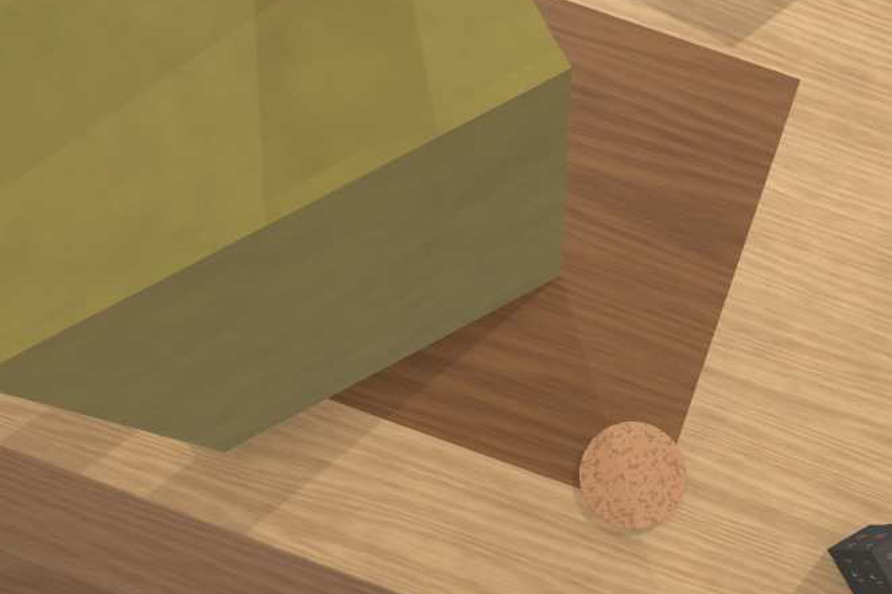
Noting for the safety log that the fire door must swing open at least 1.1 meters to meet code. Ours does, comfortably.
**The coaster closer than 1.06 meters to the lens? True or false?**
False

